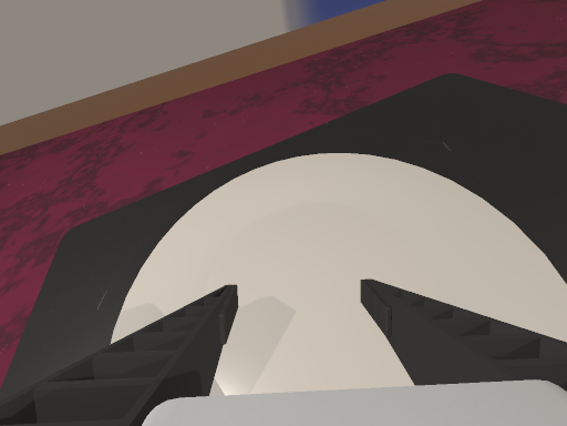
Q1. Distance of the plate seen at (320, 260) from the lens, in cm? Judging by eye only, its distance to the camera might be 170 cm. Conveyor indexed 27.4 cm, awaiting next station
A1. Around 17.2 cm

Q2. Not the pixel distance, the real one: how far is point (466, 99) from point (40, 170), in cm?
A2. Around 65.6 cm

